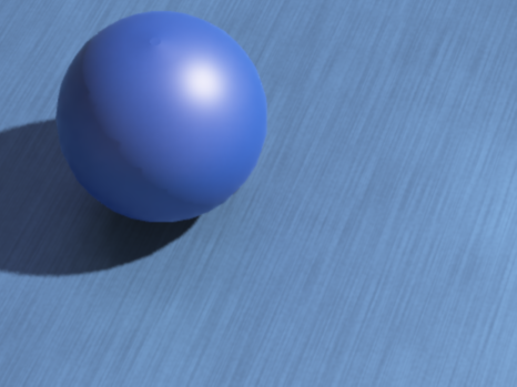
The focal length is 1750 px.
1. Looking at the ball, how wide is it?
3.9 cm
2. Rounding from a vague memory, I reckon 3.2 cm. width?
3.9 cm
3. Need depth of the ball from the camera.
31.1 cm
